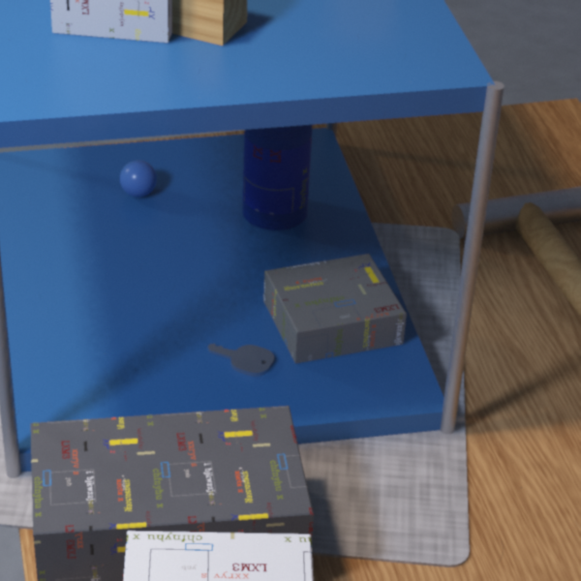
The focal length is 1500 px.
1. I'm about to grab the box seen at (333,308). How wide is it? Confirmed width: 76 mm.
76 mm.
